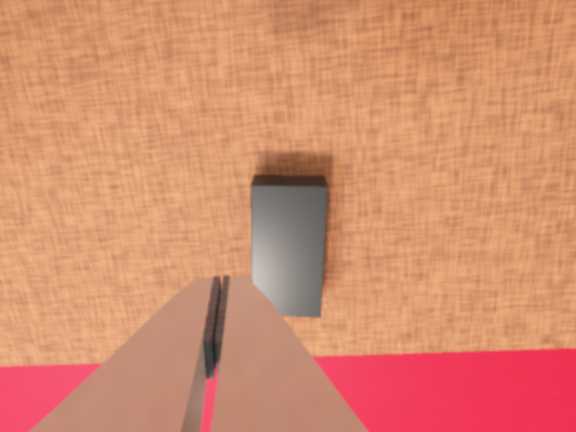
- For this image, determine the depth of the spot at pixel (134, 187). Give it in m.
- Approximately 0.22 m.
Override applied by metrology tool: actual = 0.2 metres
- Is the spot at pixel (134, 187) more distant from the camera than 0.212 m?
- No.
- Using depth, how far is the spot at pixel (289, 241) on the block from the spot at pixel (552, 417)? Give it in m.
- Approximately 0.19 m.
